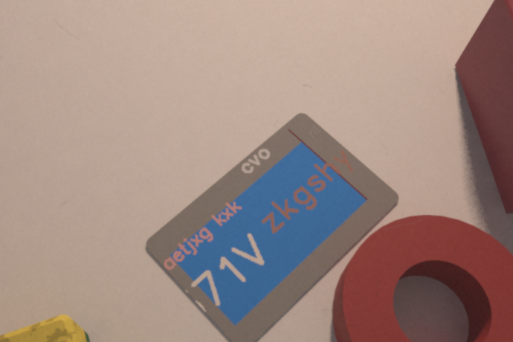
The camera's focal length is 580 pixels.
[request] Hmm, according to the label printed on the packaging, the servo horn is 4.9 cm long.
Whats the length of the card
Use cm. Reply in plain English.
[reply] I make the card about 8.6 cm.
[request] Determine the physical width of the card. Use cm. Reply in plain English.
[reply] My estimate is 5.4 cm.
